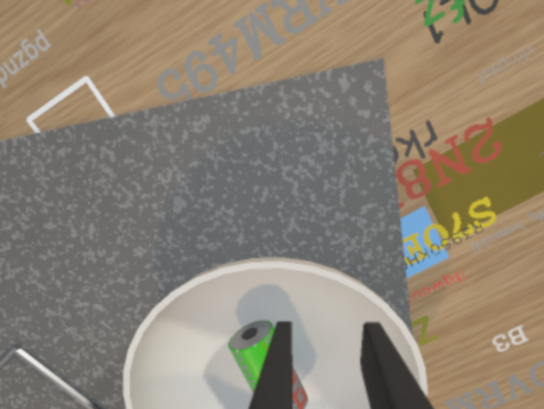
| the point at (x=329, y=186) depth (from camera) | 20.3 cm |
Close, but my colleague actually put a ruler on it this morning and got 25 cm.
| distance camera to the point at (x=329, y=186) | 25 cm |
